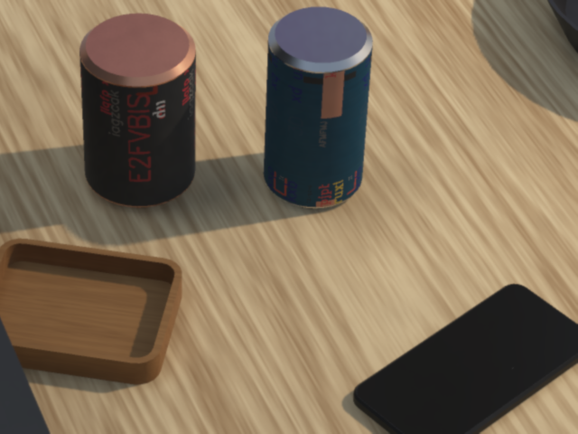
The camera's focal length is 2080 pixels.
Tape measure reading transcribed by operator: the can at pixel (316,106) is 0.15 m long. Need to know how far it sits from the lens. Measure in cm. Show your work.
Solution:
Physical size = 15.0 cm (your figure)
Edges: (308, 207), (322, 8)
Size in the image = √((322 − 308)² + (207 − 8)²) = 199 px
Depth = focal length × physical size / size in the image = 2080 × 15.0 / 199 = 156.8 cm
